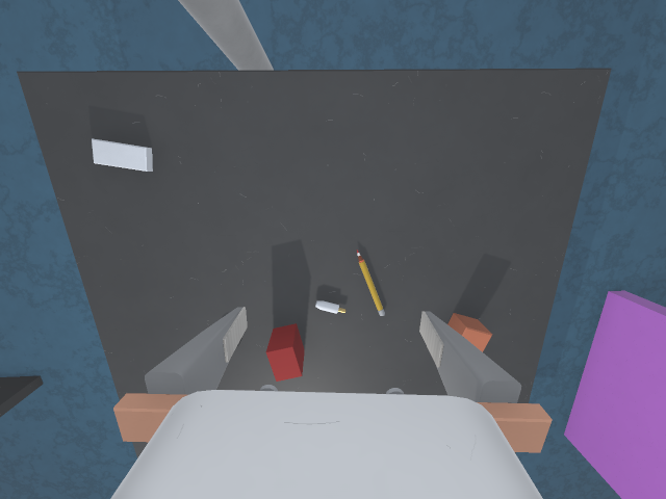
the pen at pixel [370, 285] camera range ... 34.9 cm.
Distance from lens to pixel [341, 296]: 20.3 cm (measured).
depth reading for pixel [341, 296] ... 20.3 cm.
